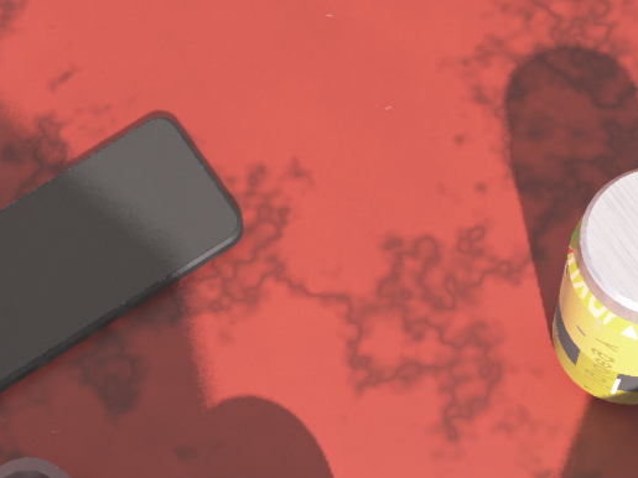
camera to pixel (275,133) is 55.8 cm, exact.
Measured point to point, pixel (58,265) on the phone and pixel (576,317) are 23.3 cm apart.
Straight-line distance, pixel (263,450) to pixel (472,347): 10 cm.
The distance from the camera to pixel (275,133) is 55.8 cm.
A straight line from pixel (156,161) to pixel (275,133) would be 5.7 cm long.
